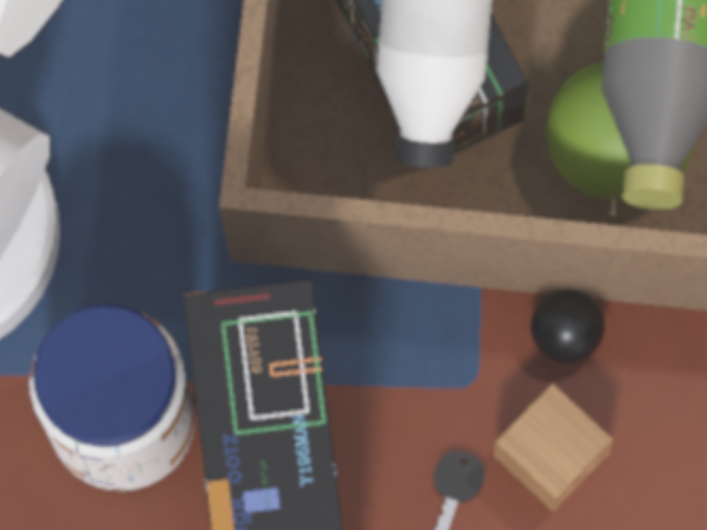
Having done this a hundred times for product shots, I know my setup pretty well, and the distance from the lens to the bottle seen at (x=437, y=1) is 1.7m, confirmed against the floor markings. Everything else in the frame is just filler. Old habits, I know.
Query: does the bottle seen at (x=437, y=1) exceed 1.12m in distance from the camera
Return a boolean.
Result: True
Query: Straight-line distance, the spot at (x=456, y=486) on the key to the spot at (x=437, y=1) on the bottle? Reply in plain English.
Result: 0.24m
